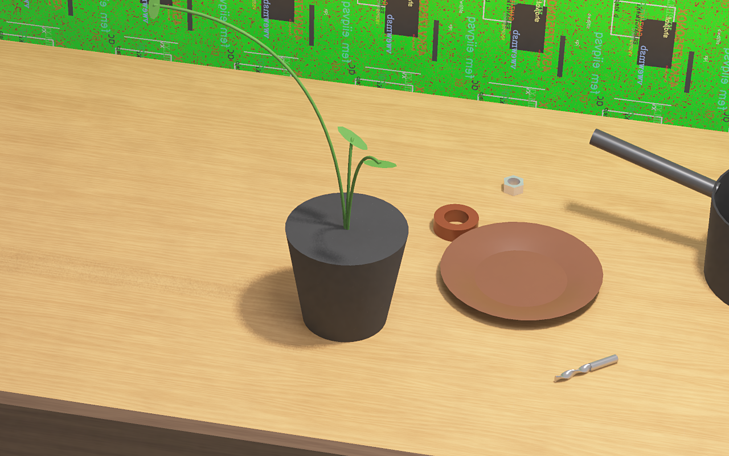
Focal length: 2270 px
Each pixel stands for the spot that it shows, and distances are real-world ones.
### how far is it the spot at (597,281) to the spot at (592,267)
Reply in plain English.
That's roughly 0.03m.

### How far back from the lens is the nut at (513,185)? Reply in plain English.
Maybe 3.02m.

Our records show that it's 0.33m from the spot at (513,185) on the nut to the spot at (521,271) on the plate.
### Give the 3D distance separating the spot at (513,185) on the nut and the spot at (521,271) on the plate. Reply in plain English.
0.33m

